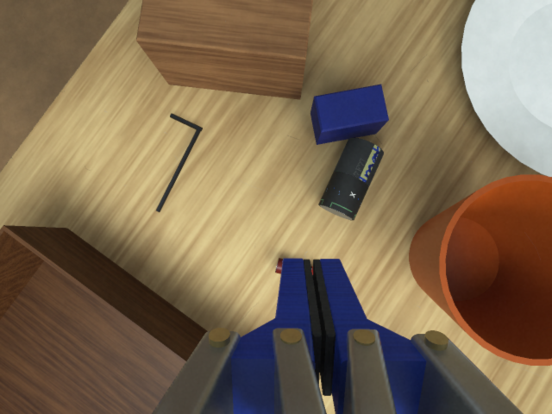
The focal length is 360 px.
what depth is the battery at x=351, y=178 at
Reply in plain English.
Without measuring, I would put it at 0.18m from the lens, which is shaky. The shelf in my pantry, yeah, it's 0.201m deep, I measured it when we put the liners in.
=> The camera is separated from the battery at x=351, y=178 by 0.235m.
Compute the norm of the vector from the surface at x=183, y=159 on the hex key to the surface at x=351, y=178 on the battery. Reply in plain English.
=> A straight line from the surface at x=183, y=159 on the hex key to the surface at x=351, y=178 on the battery would be 0.119m long.
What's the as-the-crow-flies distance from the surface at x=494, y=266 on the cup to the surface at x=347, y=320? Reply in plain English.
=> Measured in 3D, the distance from the surface at x=494, y=266 on the cup to the surface at x=347, y=320 is 0.211m.
